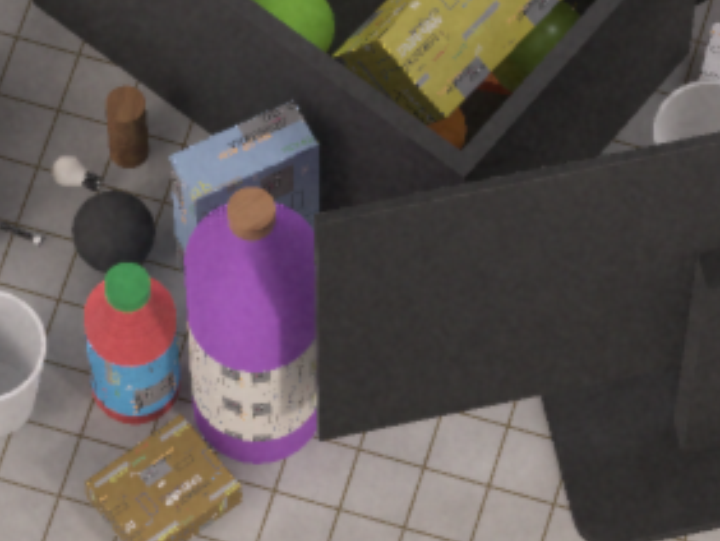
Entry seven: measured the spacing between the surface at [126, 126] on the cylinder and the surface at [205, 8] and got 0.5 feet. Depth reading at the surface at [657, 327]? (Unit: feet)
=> ~12.6 feet.
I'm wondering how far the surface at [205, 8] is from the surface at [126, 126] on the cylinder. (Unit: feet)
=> 0.5 feet.
